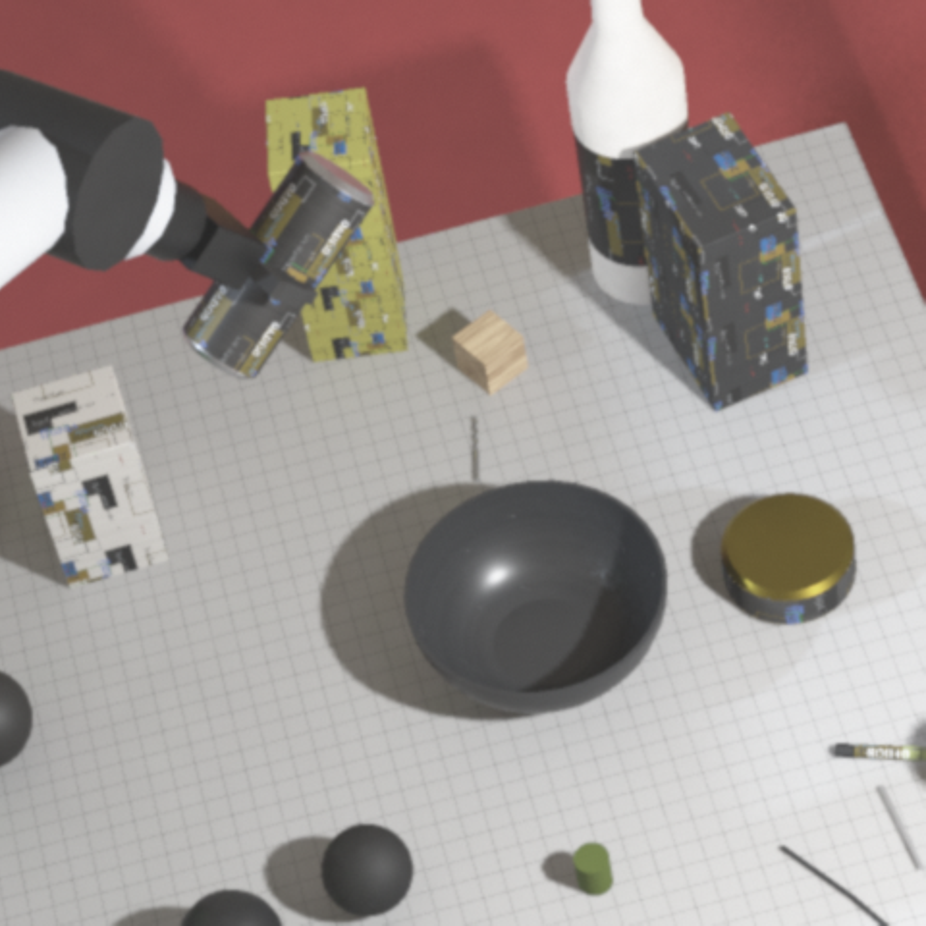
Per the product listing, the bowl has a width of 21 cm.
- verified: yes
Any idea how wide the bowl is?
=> 21 cm
